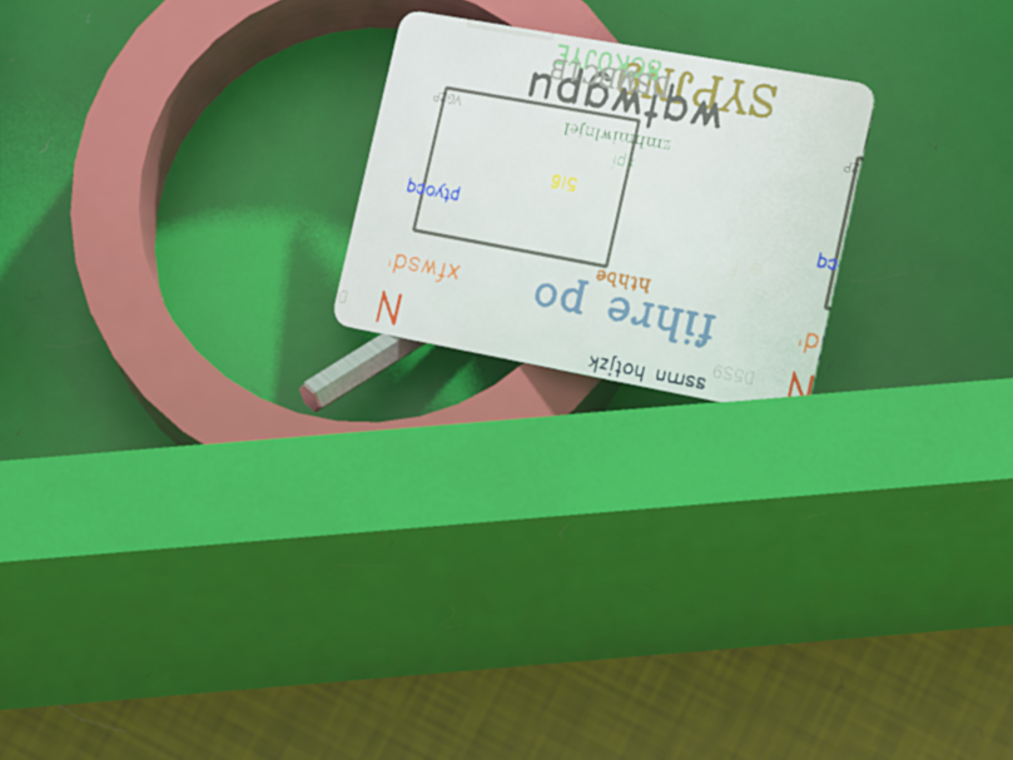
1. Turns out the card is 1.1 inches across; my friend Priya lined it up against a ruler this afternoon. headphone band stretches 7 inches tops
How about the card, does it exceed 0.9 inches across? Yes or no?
yes
